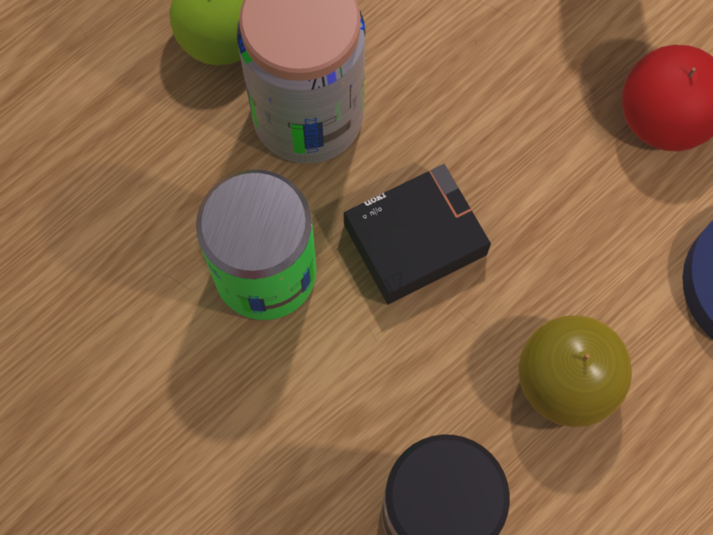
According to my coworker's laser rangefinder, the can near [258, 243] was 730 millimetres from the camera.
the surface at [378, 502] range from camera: 790 millimetres
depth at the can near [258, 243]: 730 millimetres
